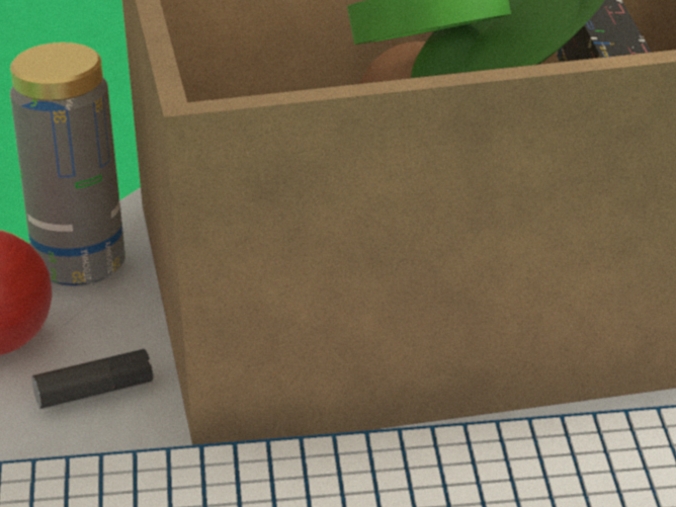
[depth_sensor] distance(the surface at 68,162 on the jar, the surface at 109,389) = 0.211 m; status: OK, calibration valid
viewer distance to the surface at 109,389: 1.763 m
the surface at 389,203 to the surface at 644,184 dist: 0.199 m
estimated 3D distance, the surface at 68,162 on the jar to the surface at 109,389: 0.211 m
